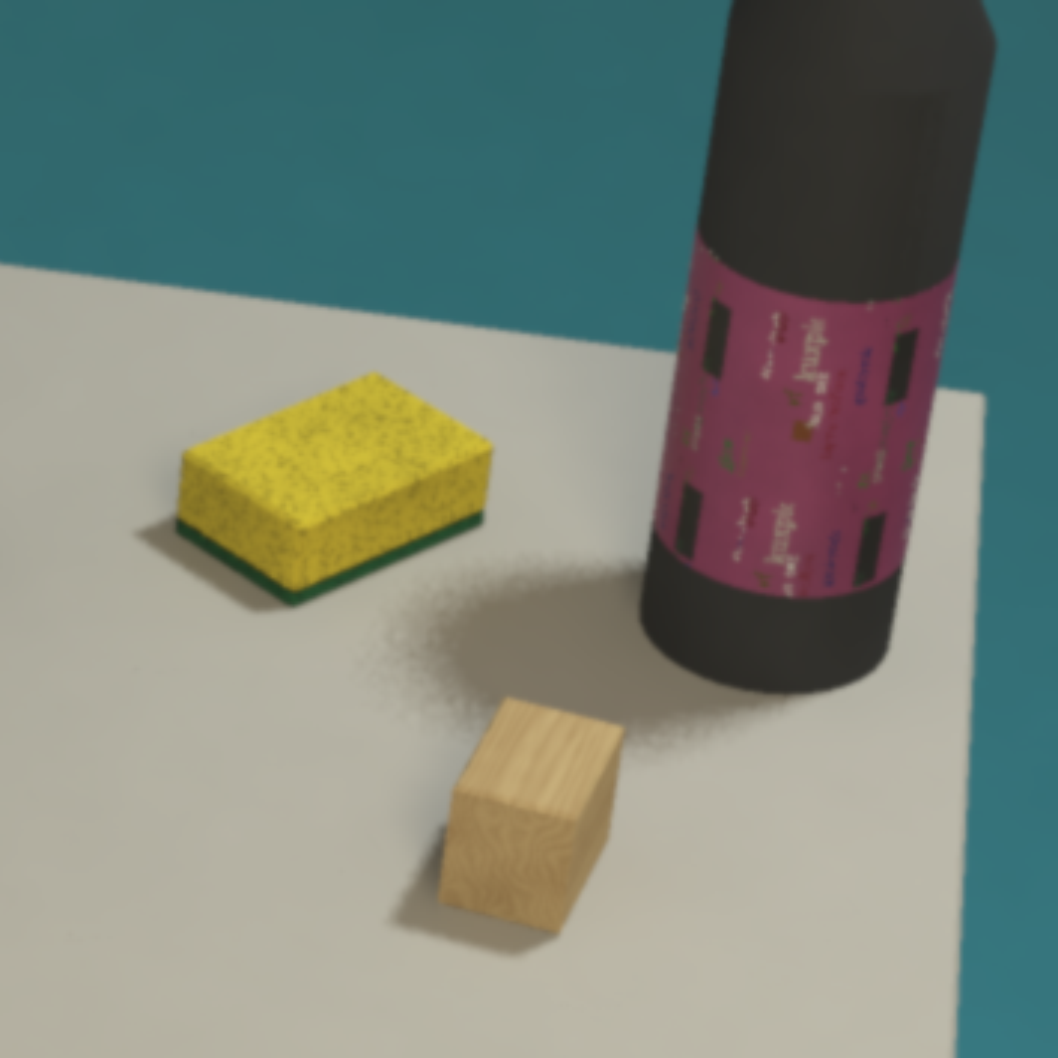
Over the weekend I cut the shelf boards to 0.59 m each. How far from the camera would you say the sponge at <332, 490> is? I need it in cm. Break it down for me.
Actual span ~ 10.7 cm
Endpoints: (196, 547), (470, 429)
Span in the image = sqrt((470 - 196)**2 + (547 - 429)**2) = 298 px
Focal length ~ 6140 px
Depth = focal length * actual span / span in the image = 6140 * 10.7 / 298 = 220.5 cm
